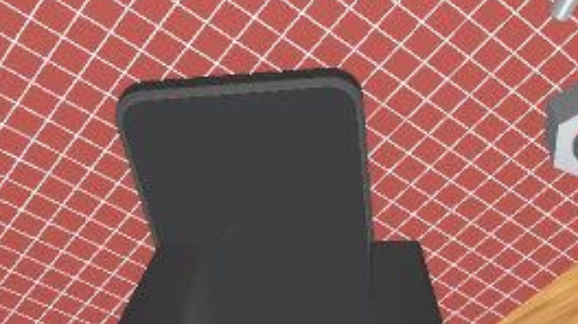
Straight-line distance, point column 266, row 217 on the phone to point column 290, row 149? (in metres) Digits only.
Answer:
0.027
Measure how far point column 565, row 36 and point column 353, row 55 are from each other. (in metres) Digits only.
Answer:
0.058
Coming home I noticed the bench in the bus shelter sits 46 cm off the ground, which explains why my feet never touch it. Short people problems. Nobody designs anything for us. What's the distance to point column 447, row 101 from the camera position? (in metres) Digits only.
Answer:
0.232
